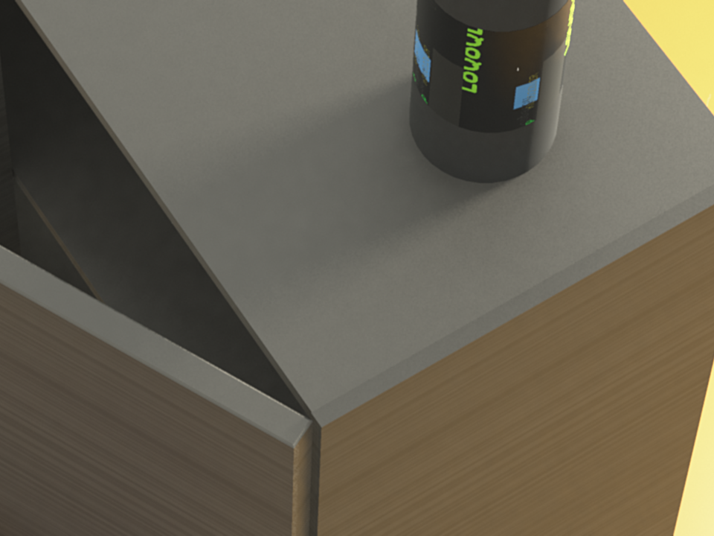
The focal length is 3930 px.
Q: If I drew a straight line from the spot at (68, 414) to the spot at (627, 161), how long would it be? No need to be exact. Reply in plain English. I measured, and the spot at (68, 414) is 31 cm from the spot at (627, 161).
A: Straight line: 31 cm.
